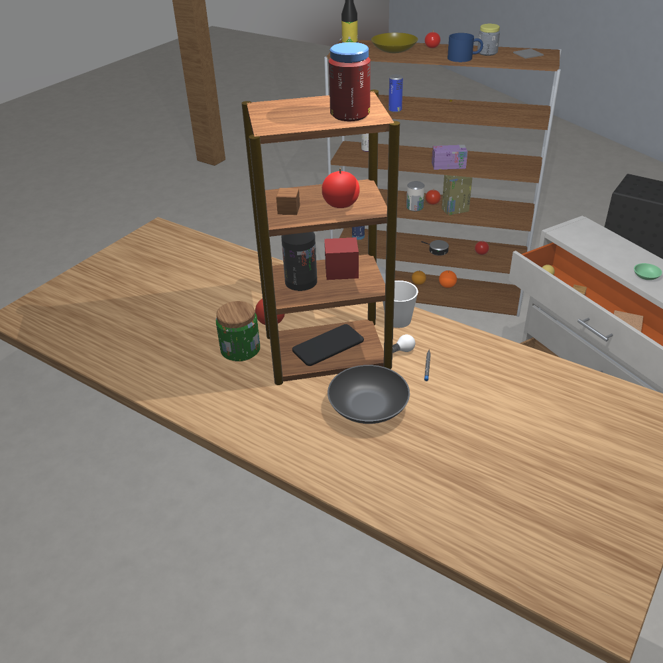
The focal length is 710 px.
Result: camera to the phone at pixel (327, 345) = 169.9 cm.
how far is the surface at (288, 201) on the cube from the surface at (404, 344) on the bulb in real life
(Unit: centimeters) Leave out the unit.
47.2
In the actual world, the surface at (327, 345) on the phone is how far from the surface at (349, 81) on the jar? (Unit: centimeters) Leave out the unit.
64.9
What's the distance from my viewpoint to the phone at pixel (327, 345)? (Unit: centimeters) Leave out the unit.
169.9
